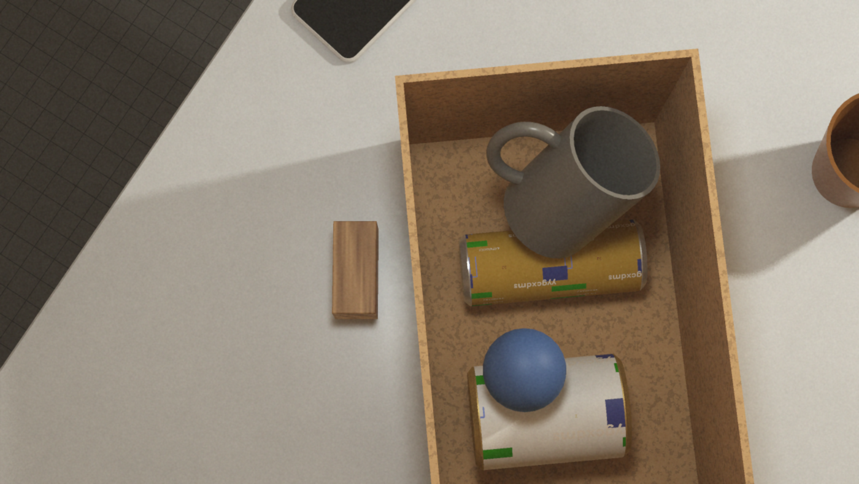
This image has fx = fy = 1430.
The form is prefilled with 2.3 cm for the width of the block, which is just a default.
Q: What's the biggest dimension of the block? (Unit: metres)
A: 0.072 metres
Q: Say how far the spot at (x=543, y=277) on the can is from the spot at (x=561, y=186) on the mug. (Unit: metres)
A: 0.101 metres
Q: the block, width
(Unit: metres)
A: 0.033 metres
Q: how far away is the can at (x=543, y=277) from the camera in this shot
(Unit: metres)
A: 1.03 metres
